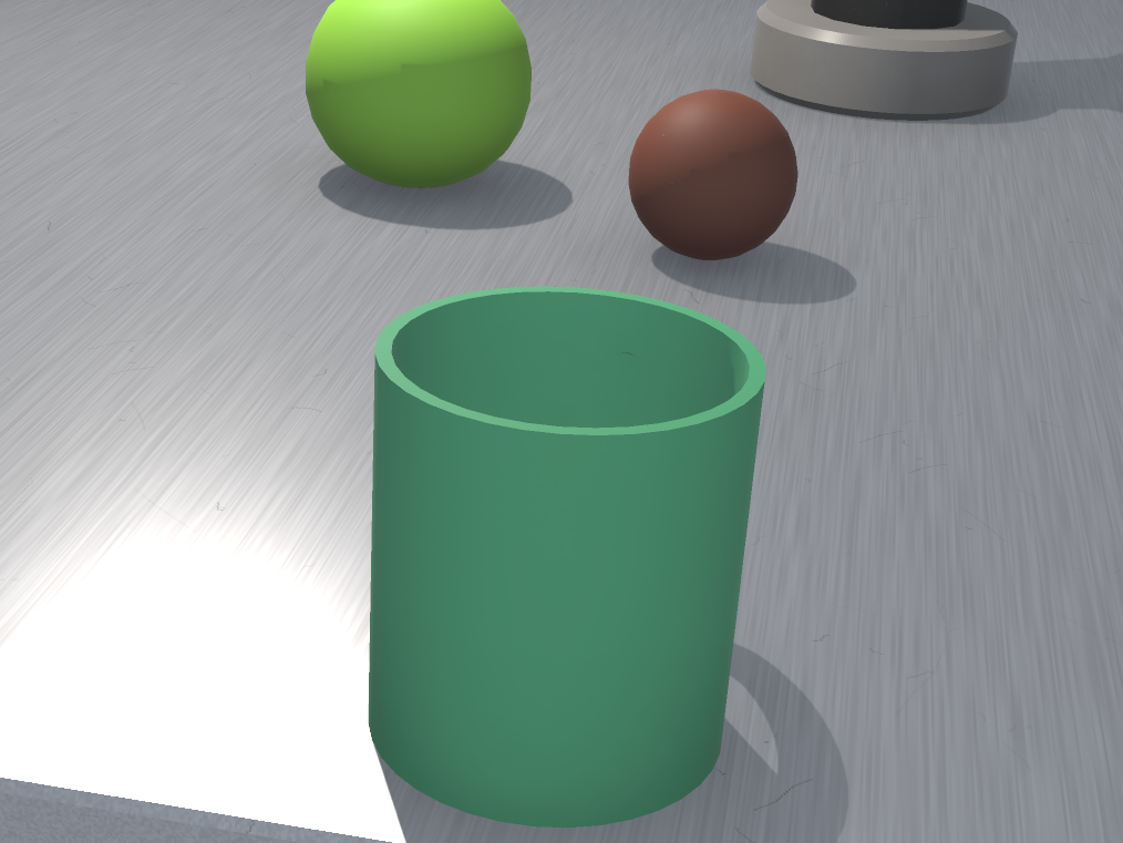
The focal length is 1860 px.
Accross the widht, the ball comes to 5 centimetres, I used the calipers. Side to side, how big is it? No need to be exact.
5 centimetres wide.
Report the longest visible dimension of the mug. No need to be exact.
10 centimetres end to end.
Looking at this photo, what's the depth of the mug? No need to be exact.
29 centimetres.
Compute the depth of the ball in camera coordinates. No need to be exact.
That's 54 centimetres.
